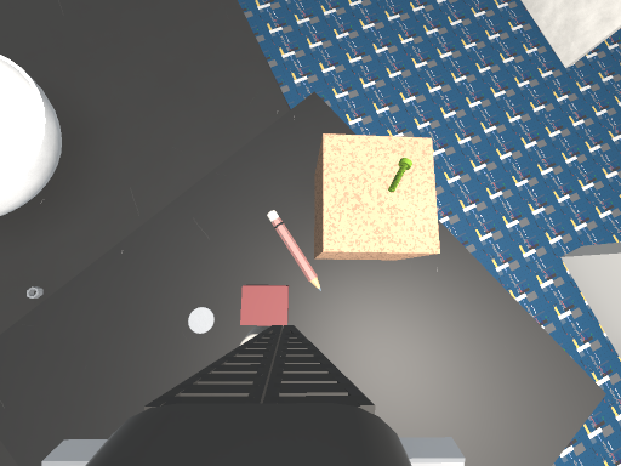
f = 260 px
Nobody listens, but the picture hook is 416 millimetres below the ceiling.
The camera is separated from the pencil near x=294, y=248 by 259 millimetres.
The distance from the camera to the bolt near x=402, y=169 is 190 millimetres.
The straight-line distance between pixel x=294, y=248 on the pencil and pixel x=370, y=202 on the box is 98 millimetres.
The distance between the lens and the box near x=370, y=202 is 192 millimetres.
